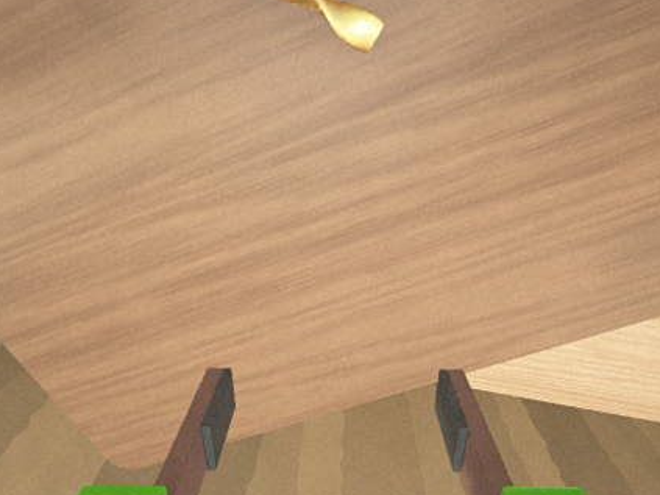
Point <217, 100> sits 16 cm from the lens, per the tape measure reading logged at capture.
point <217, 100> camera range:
16 cm
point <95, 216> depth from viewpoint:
18.1 cm
